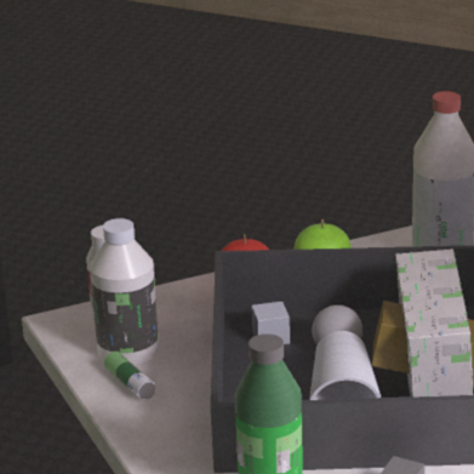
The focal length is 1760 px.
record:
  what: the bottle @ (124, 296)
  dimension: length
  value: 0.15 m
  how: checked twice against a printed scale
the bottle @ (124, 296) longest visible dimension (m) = 0.15
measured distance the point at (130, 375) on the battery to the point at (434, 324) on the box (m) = 0.32
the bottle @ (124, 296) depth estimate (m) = 1.79
